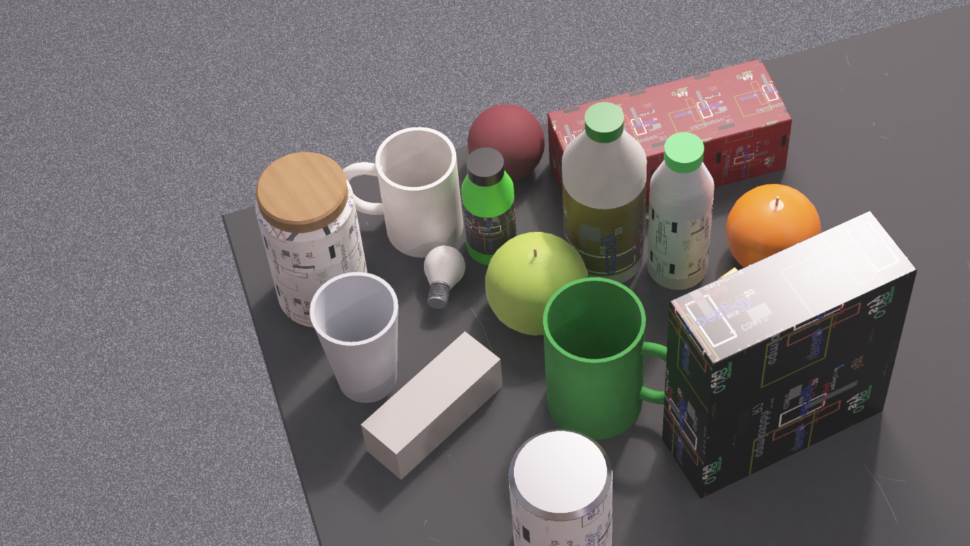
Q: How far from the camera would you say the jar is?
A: 1.4 meters from the camera.
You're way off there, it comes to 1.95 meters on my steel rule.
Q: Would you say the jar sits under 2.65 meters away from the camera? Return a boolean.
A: True
